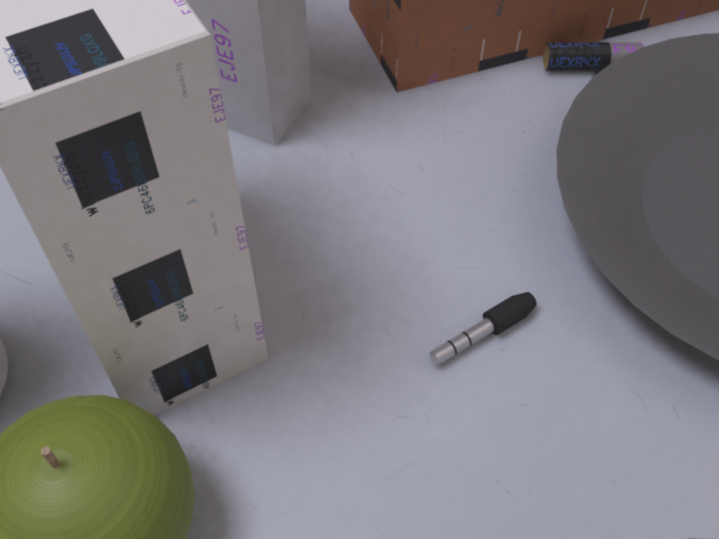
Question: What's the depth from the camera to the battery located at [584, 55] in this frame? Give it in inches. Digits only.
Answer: 17

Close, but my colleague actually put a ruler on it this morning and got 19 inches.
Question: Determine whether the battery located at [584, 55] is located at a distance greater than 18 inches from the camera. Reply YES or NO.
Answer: YES.

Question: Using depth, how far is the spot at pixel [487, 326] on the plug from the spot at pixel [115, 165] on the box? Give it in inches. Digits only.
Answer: 8

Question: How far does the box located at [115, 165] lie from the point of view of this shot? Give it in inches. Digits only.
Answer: 10

